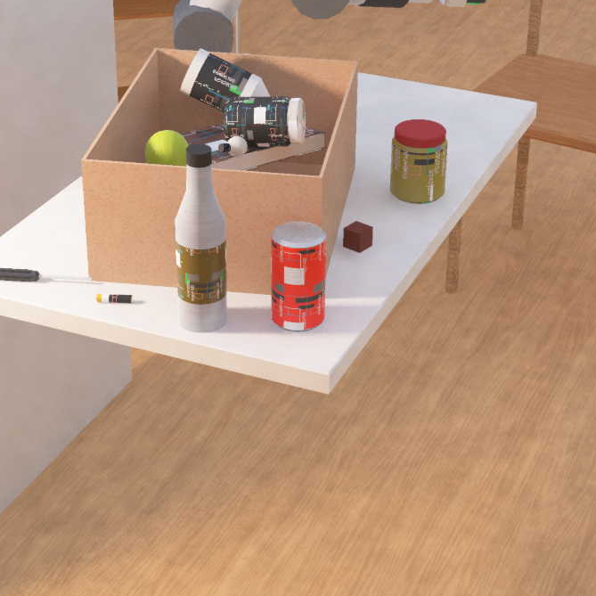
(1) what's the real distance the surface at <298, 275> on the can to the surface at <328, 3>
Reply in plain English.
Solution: Between the surface at <298, 275> on the can and the surface at <328, 3>, the distance is 1.8 ft.
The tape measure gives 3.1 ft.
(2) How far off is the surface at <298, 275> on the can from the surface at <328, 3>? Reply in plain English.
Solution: Measured in 3D, the distance from the surface at <298, 275> on the can to the surface at <328, 3> is 3.1 ft.
